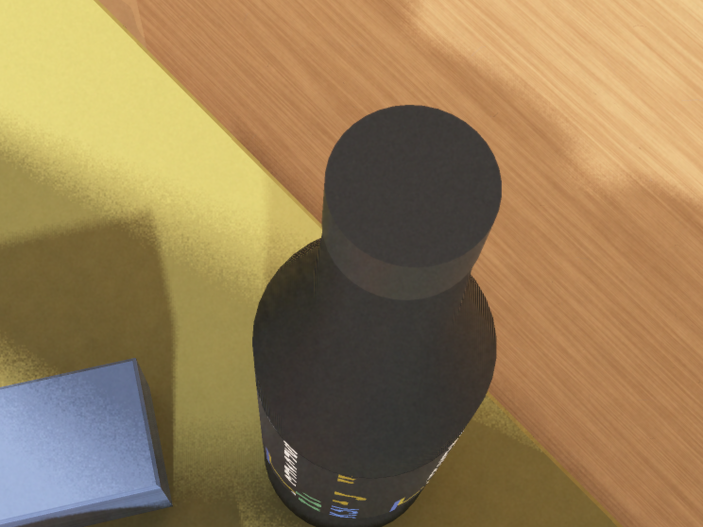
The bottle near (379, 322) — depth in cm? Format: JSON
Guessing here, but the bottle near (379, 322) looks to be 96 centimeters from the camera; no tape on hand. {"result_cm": 22}
